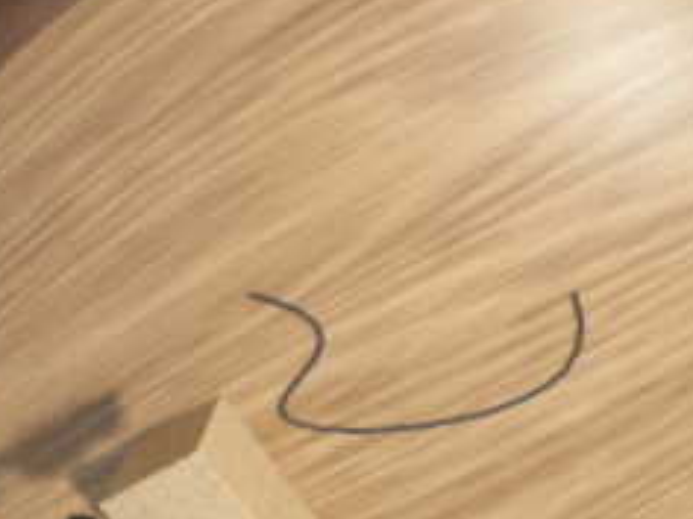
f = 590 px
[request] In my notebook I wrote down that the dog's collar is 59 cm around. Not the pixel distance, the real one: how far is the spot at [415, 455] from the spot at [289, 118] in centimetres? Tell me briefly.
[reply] ~21.3 cm
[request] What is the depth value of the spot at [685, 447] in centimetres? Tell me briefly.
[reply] Roughly 35 cm from the viewpoint.
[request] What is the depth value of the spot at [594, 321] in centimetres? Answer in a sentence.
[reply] It's about 33 cm away.
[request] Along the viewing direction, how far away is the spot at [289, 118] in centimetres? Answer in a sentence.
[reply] It's 30.6 cm away.
